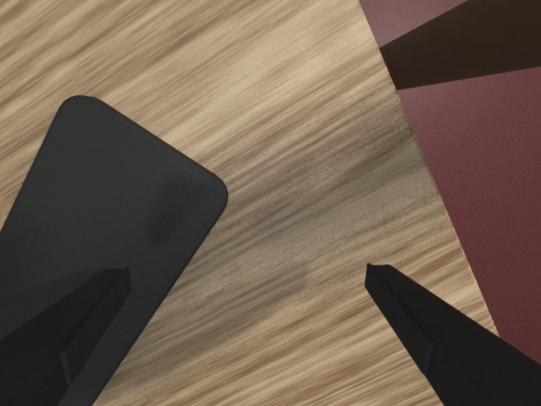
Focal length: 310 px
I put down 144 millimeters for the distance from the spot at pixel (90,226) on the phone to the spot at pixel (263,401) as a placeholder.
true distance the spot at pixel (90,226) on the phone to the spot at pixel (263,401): 131 millimeters
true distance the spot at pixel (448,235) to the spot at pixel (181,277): 129 millimeters
